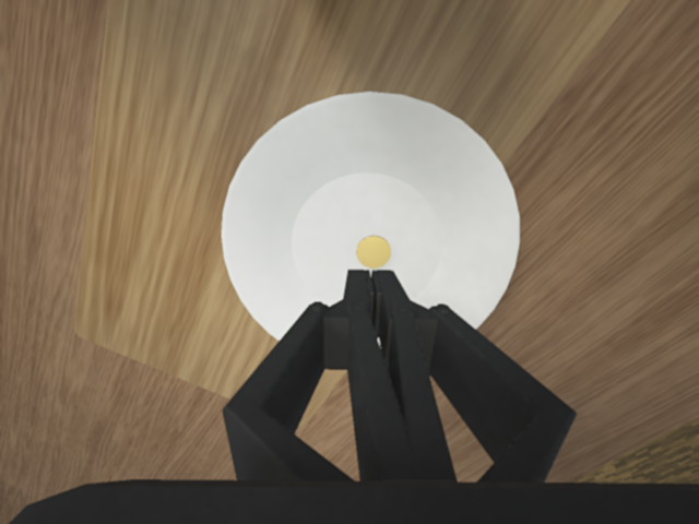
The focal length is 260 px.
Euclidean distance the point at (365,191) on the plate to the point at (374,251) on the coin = 4.3 cm
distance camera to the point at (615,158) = 16.2 cm
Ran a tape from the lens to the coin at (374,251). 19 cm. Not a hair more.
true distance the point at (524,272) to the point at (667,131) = 10.9 cm
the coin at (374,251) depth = 19 cm
